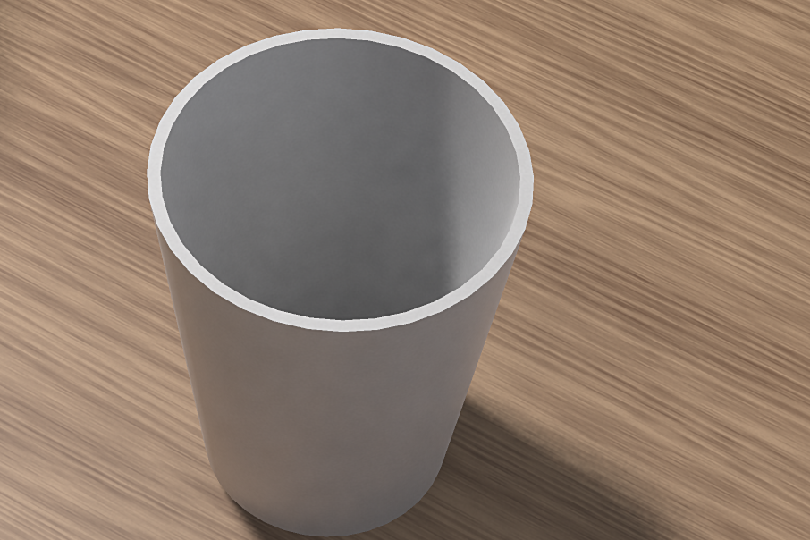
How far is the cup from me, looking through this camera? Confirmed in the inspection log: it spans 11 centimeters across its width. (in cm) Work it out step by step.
True span ≈ 11.0 cm (given)
Edge pixels: (153, 216), (487, 335)
Span in the image = √((487 - 153)² + (335 - 216)²) = 355 px
Focal length ≈ 3150 px
Distance = focal length · true span / span in the image = 3150 · 11.0 / 355 = 97.6 cm
